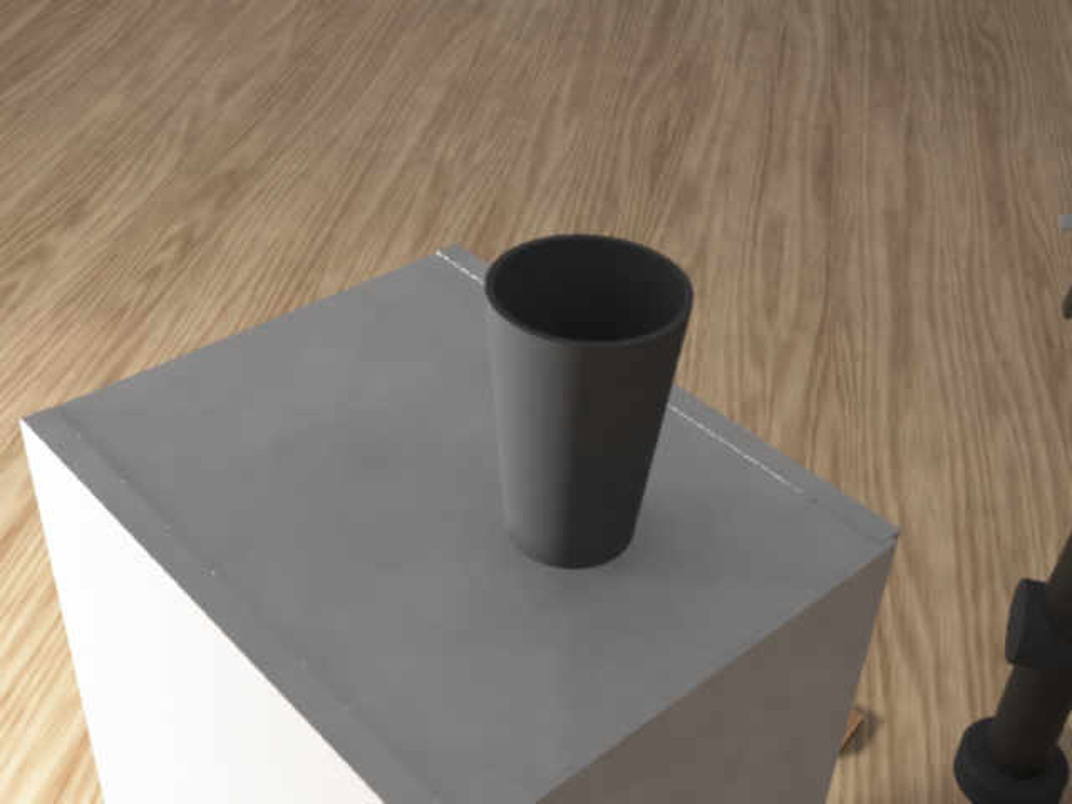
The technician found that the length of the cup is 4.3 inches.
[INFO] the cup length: 4.3 inches
